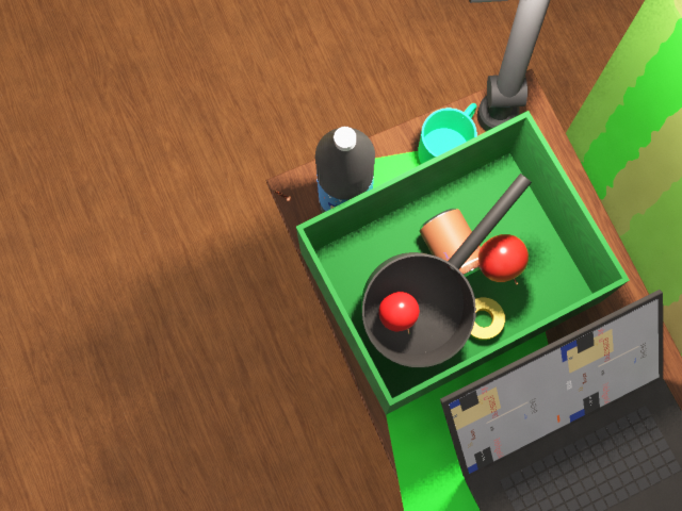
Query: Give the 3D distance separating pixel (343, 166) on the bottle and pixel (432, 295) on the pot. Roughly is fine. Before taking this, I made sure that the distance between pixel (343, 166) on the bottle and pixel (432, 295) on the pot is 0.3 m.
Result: 0.3 m
